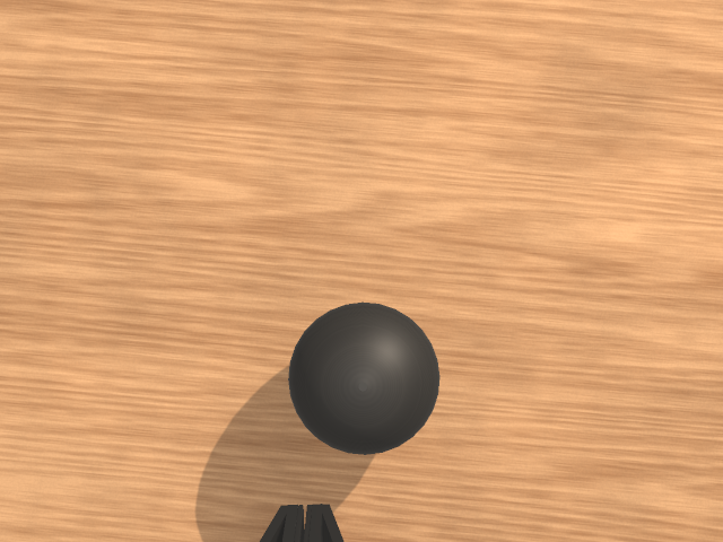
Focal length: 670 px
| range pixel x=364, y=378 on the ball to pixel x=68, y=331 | 13.7 cm |
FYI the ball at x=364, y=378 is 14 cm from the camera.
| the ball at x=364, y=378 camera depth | 14 cm |
